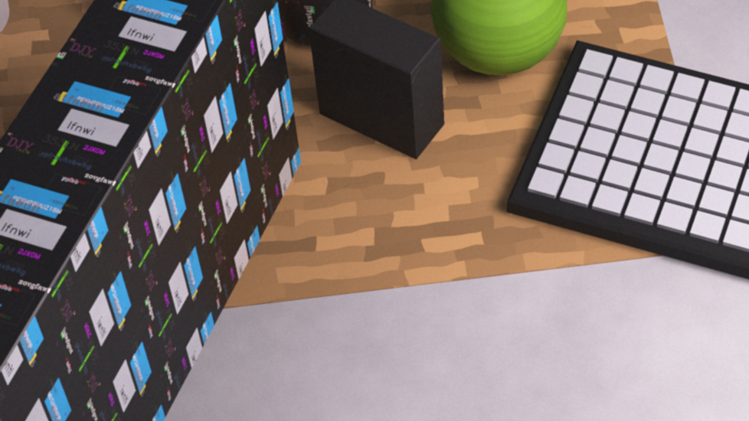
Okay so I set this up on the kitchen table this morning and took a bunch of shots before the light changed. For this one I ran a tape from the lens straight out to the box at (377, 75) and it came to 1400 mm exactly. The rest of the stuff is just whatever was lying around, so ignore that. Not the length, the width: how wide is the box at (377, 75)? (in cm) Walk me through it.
Depth = 140.0 cm (given)
Opposite edges: (310, 43), (443, 106)
Apparent size = sqrt((443 - 310)**2 + (106 - 43)**2) = 147 px
Focal length ~ 1780 px
Real size = depth * apparent size / focal length = 140.0 * 147 / 1780 = 11.6 cm
